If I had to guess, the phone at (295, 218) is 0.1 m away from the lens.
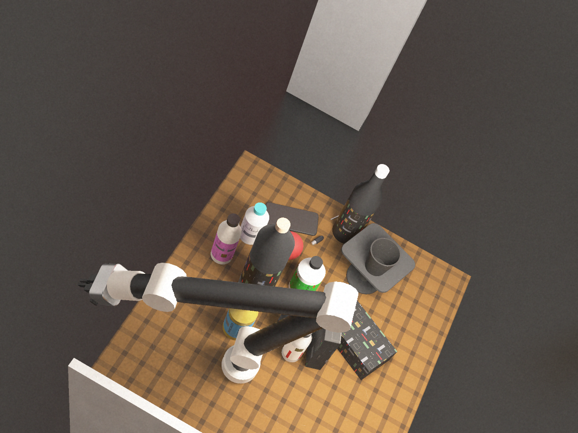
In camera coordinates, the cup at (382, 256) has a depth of 1.87 m.
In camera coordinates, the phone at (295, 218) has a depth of 2.02 m.
